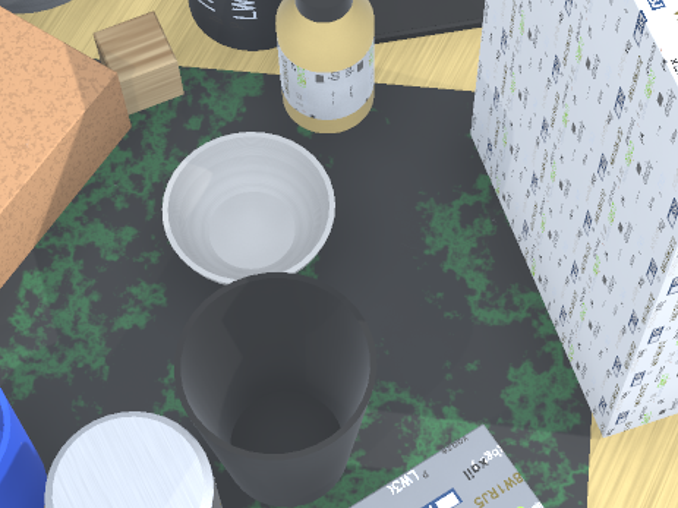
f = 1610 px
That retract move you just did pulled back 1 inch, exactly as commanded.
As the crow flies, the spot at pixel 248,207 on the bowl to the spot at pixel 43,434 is 6 inches.
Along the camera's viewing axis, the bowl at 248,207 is 34 inches out.
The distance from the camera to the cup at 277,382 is 32 inches.
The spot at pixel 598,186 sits 27 inches from the camera.
